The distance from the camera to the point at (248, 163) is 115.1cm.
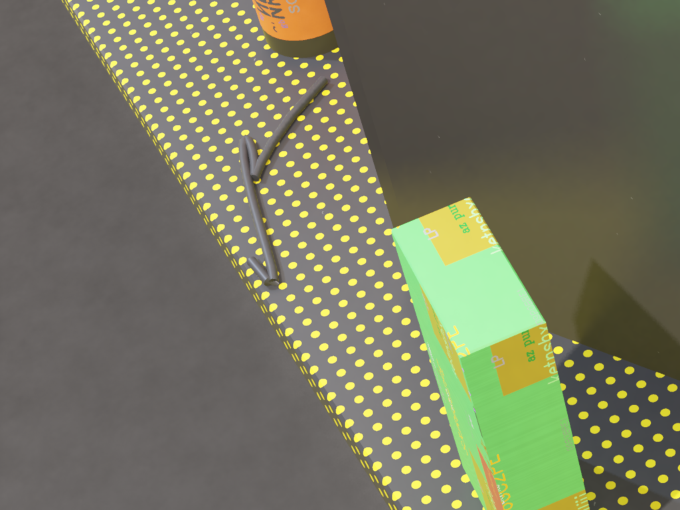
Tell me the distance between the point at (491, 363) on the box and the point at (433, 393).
21.7cm.
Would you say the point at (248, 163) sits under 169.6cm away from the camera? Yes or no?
Yes.
